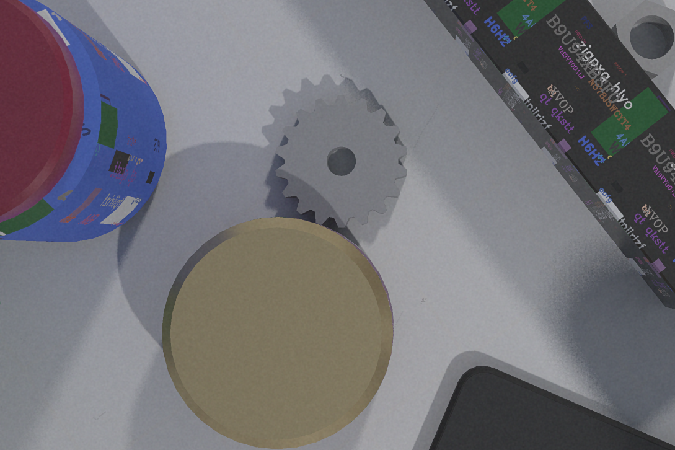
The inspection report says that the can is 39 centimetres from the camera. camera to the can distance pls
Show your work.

Distance: about 39.0 cm (from the question)
No estimate is needed, so the answer is 39.0 cm.
